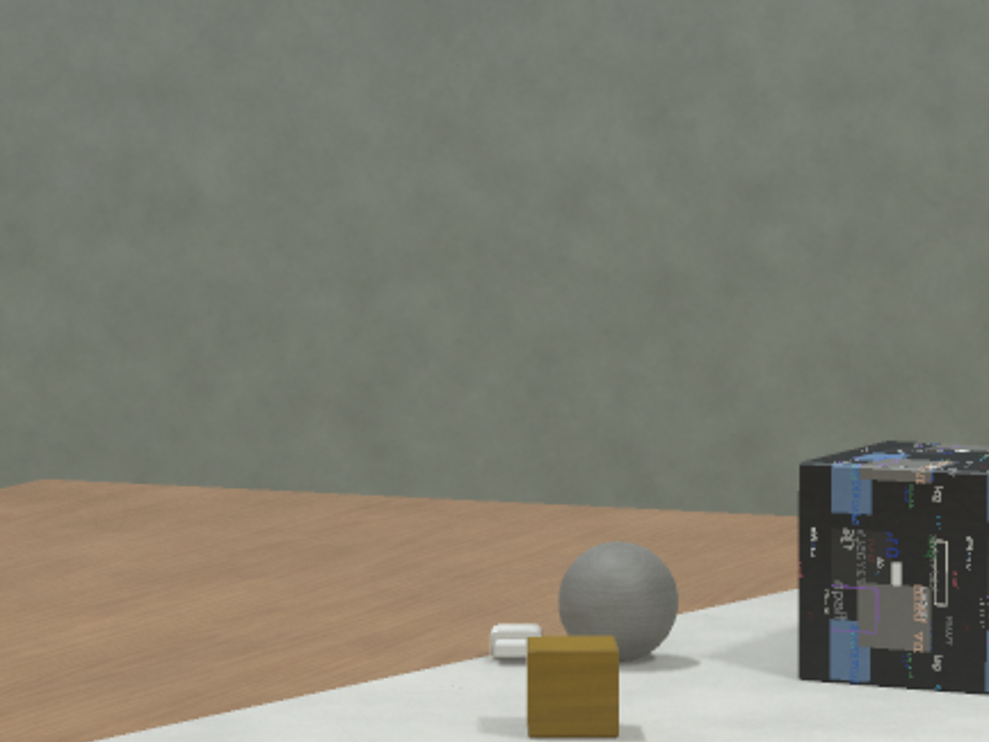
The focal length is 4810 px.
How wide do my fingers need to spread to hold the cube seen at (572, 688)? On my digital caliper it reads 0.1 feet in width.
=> 0.1 feet
